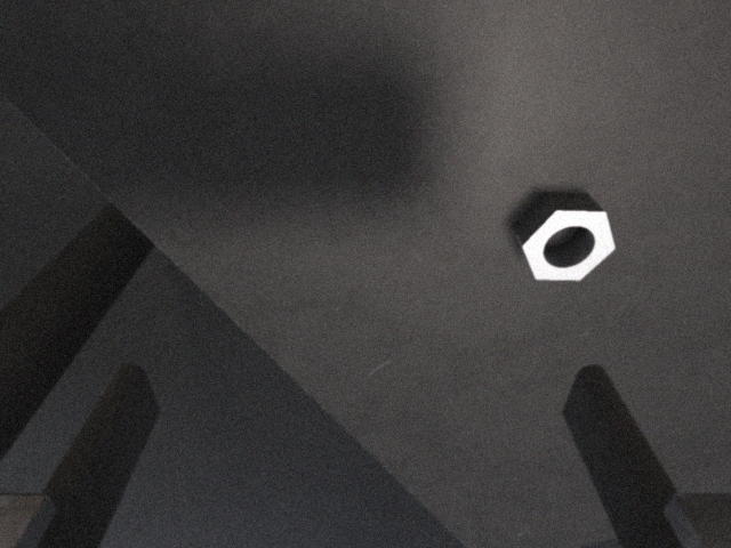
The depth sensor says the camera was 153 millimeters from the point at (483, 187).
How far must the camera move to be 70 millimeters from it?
That comes to 83 millimeters.

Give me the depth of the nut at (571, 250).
The depth is 160 millimeters.

